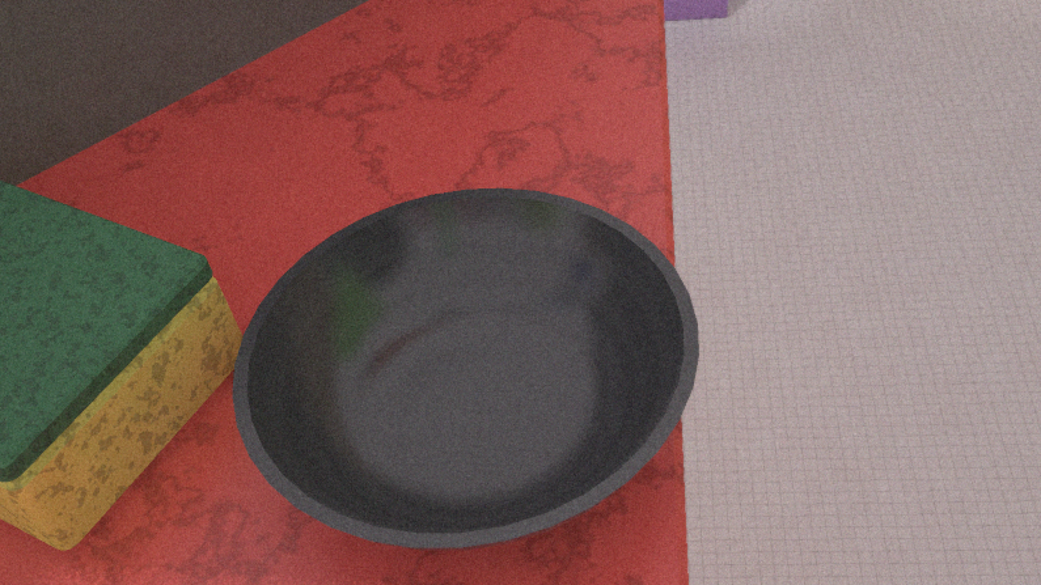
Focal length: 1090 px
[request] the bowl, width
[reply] 3.7 inches
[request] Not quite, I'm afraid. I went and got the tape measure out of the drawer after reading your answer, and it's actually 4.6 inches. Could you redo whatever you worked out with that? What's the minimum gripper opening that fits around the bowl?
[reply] 4.6 inches
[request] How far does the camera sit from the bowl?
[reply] 12.1 inches
